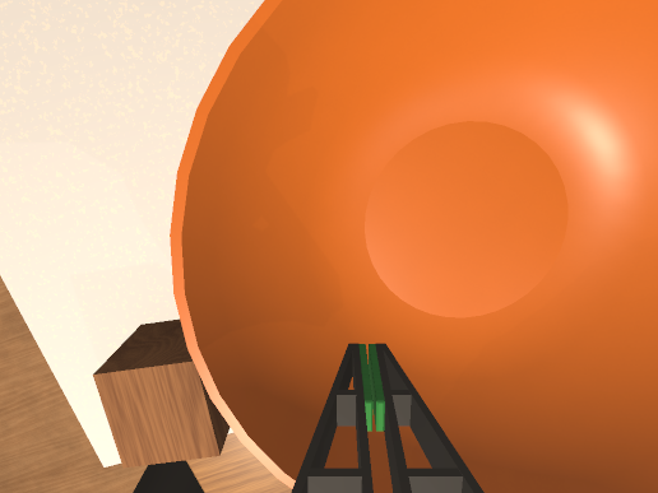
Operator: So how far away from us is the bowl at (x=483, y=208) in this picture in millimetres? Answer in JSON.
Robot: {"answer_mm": 160}
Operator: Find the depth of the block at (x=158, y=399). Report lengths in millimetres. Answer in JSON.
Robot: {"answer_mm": 149}
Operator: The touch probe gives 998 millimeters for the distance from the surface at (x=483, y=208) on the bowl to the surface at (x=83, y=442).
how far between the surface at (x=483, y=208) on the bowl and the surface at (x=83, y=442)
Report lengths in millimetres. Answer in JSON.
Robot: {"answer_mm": 998}
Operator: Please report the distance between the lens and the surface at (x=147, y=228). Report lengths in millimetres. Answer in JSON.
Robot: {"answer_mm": 156}
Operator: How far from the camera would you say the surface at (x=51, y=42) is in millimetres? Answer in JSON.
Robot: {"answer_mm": 137}
